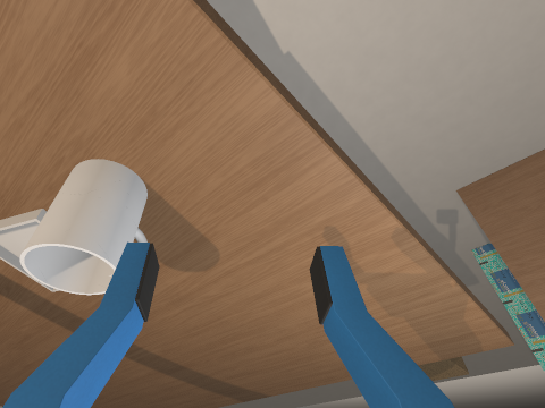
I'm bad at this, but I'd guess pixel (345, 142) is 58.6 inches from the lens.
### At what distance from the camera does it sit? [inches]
53.1 inches

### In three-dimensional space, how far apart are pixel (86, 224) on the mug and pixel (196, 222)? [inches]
5.3 inches

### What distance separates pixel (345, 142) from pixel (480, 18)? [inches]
21.8 inches

